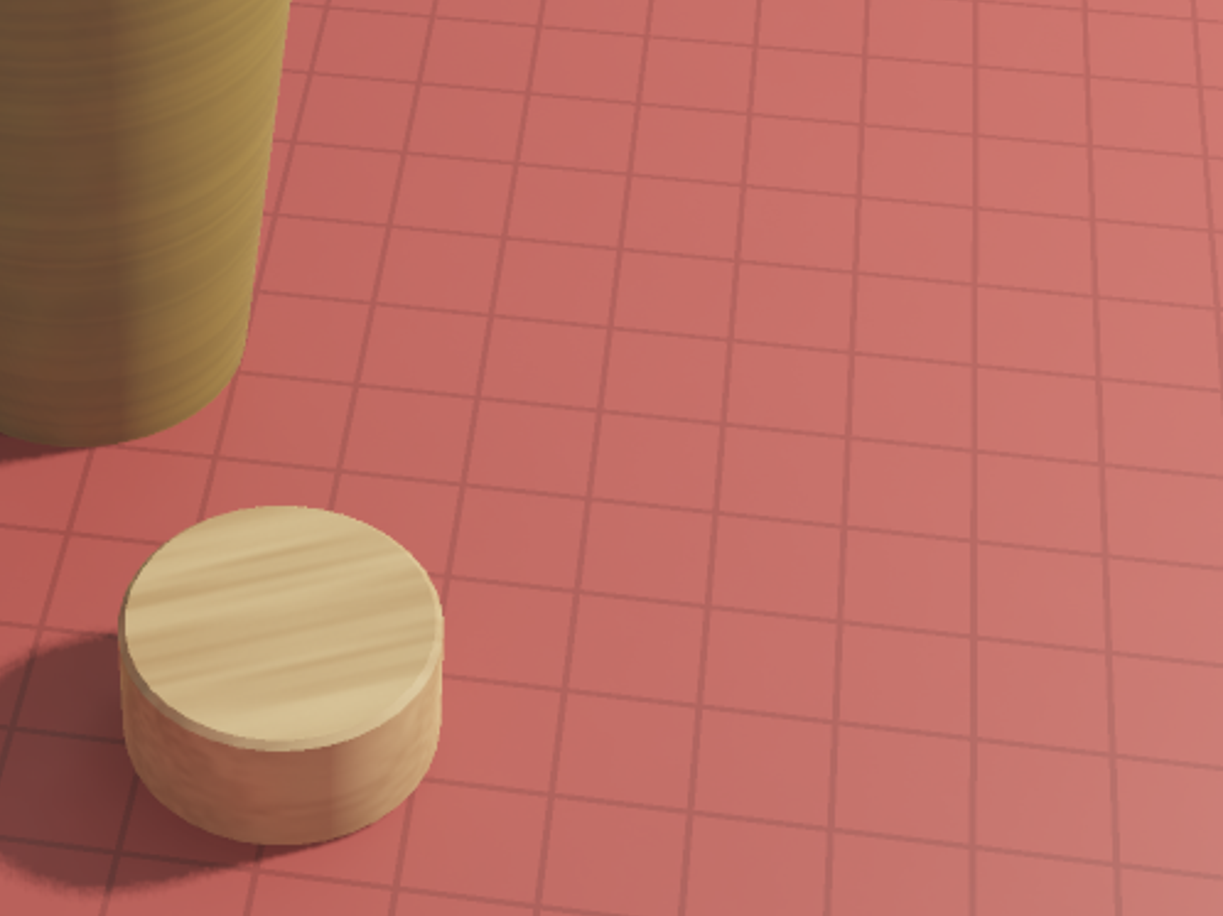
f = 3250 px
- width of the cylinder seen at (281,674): 4 cm
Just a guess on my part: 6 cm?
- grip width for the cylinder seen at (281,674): 4 cm
